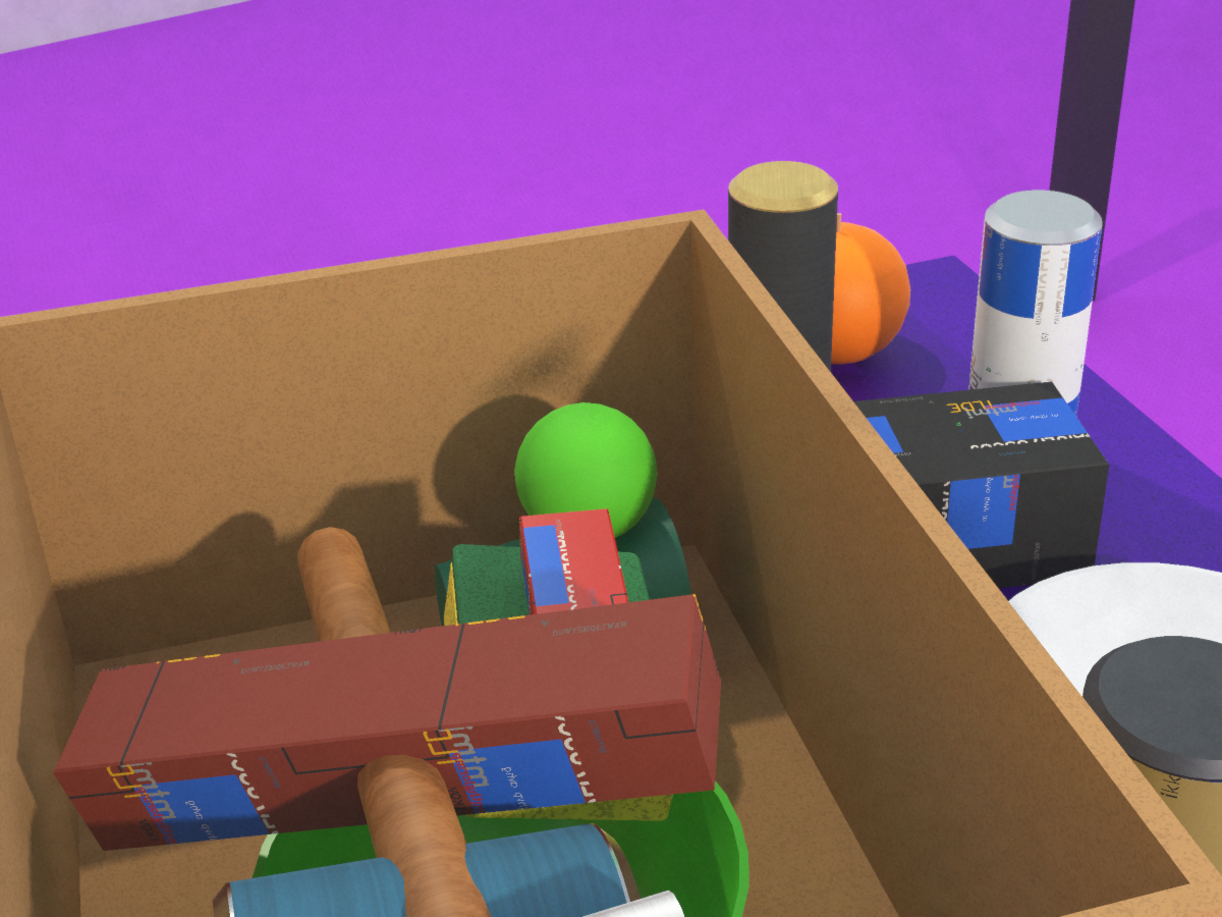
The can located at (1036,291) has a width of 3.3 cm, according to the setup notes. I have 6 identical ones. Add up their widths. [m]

0.198

